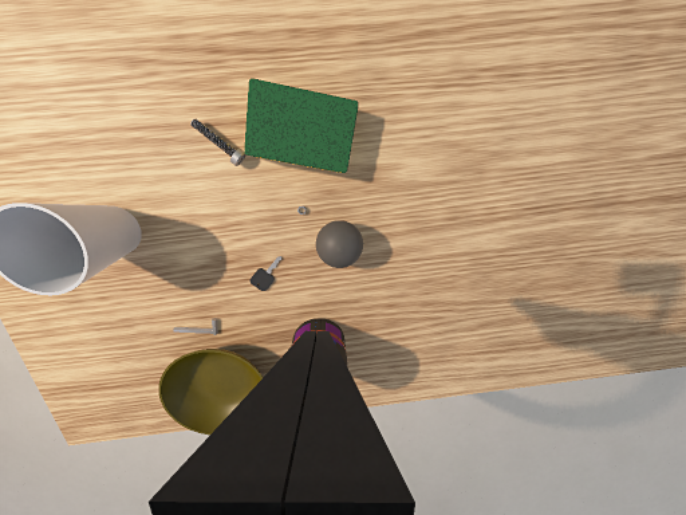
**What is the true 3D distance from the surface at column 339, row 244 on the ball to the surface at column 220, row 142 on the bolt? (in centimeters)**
Somewhere around 17.2 centimetres.

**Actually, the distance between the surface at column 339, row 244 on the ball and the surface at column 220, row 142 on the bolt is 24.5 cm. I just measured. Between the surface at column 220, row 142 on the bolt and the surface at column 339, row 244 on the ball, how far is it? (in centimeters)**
24.5 centimetres, as you mentioned.

